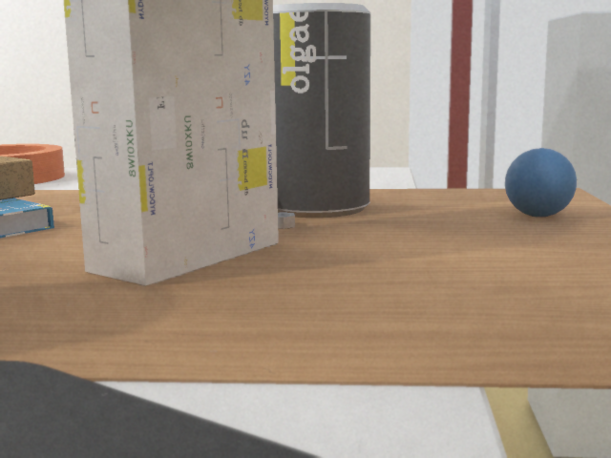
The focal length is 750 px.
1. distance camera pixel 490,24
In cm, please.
~253.5 cm
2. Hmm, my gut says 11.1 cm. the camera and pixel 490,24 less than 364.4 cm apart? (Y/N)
Y
